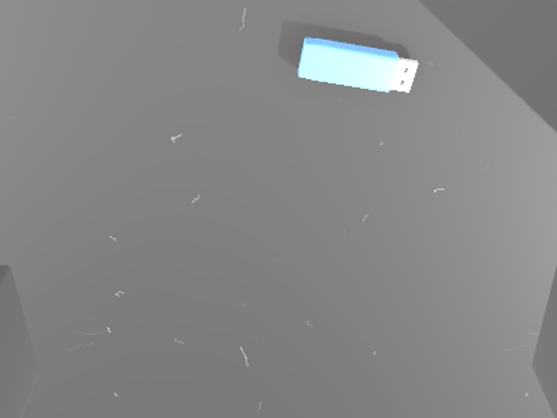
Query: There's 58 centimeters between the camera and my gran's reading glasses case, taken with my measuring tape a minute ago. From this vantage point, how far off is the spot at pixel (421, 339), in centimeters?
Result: It's roughly 40 centimeters from the lens.
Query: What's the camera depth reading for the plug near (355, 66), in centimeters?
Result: Somewhere near 28 centimeters.
